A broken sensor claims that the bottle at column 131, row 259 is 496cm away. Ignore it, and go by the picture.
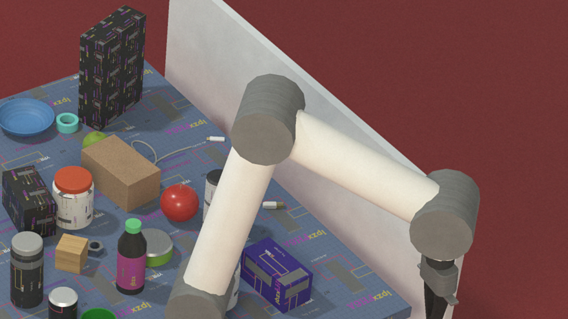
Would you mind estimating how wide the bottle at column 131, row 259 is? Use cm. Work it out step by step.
Depth: about 372.6 cm
Edge pixels: (117, 256), (146, 257)
Span in pixels = sqrt((146 - 117)^2 + (257 - 256)^2) = 29 px
Focal length: about 1960 px
Actual span = depth * span in pixels / focal length = 372.6 * 29 / 1960 = 5.5 cm
